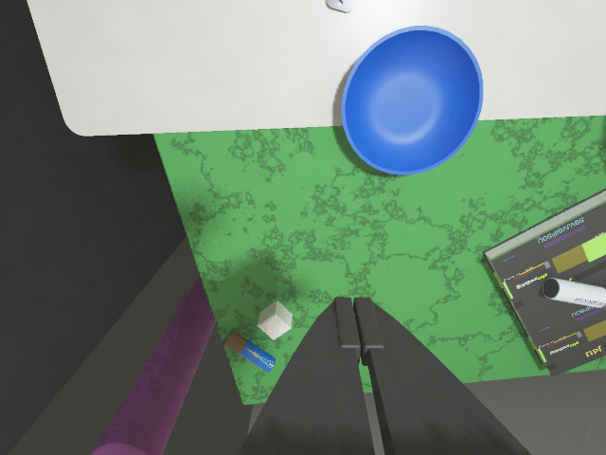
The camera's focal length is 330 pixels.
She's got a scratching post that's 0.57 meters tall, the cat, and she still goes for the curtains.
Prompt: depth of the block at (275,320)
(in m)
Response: It's roughly 0.354 meters from the lens.

